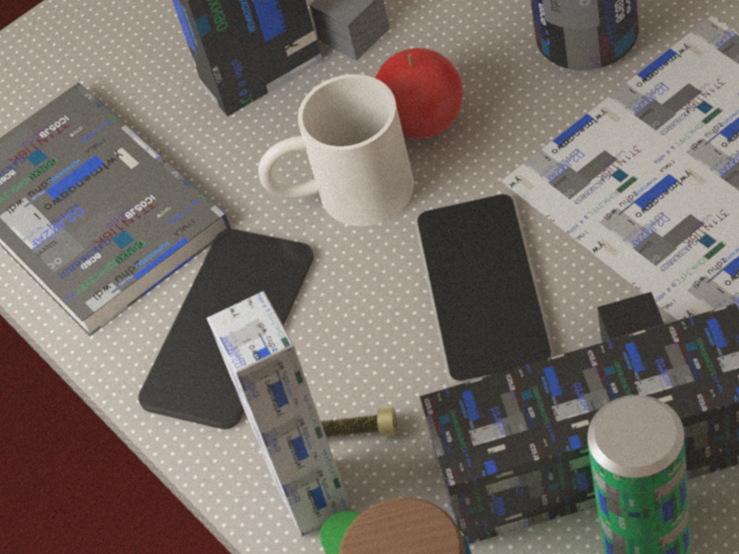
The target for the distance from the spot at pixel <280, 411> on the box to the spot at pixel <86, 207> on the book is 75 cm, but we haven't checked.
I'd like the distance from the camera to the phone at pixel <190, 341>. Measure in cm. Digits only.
130.6
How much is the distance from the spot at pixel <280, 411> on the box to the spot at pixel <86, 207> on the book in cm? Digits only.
33.7
